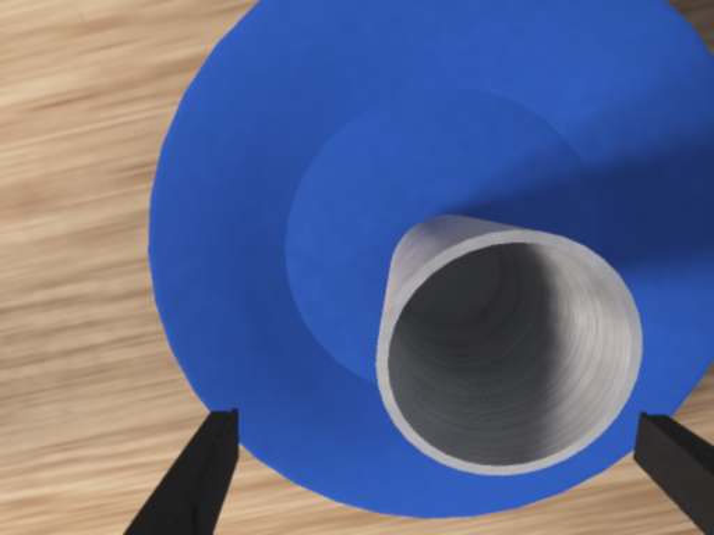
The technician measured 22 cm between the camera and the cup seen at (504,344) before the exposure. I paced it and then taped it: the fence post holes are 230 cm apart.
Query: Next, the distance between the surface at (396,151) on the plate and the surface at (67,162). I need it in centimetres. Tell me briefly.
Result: It comes to 15 cm.
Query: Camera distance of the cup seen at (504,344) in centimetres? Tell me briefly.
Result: According to the information above, 22 cm.
